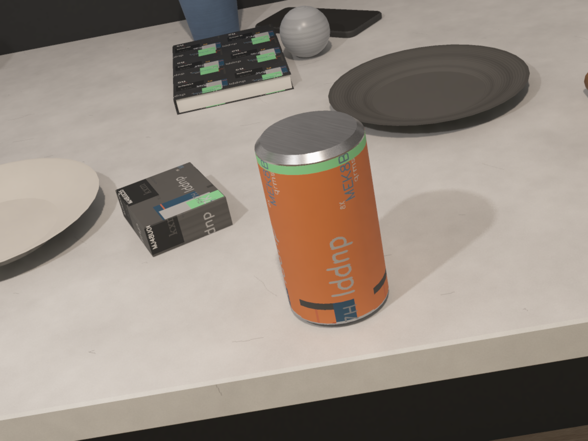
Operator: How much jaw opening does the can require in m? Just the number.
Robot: 0.064
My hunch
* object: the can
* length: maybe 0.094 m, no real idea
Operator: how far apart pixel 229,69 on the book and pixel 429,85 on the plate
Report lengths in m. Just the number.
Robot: 0.23
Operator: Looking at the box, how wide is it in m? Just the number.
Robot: 0.076
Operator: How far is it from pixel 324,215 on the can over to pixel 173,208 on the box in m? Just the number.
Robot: 0.196
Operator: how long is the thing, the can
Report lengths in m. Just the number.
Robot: 0.133
